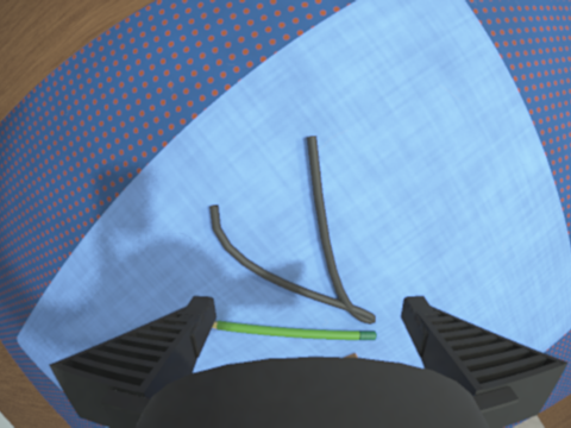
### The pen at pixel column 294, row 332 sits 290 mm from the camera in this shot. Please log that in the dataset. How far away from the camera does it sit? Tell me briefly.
From what you told me, 290 mm.

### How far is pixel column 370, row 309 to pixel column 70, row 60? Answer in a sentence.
It comes to 403 mm.

